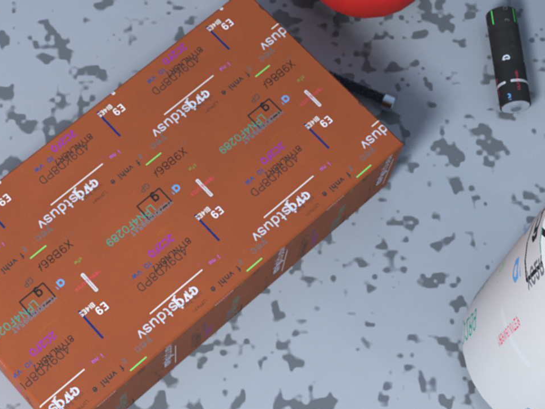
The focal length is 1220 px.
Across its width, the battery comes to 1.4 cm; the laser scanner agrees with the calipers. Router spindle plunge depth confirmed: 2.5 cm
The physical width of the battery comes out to 1.4 cm.
